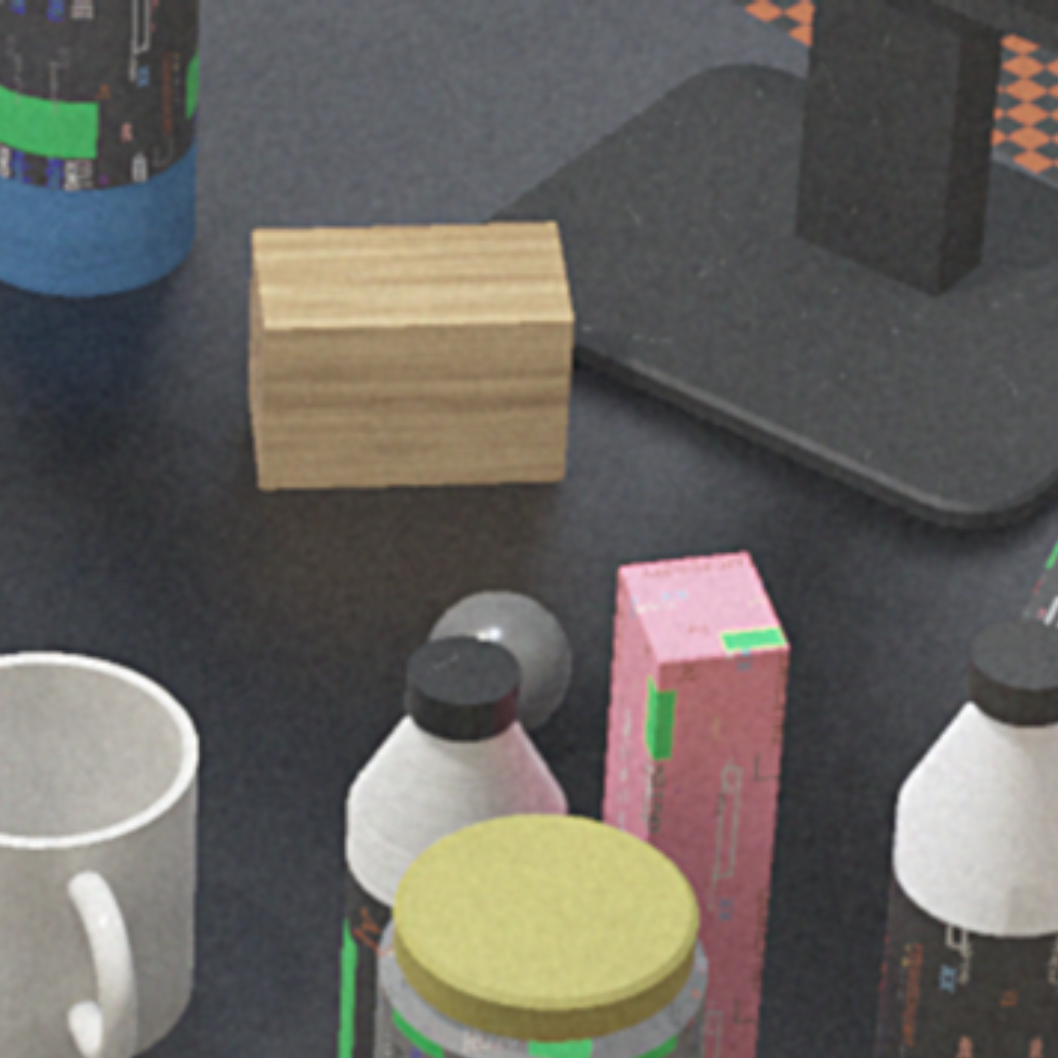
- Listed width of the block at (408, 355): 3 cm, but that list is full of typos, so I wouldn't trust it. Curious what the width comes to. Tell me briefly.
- Around 10 cm across.
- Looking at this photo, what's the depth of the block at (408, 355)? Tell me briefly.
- Its depth is about 220 cm.
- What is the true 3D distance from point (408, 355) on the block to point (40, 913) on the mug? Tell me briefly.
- That's roughly 30 cm.
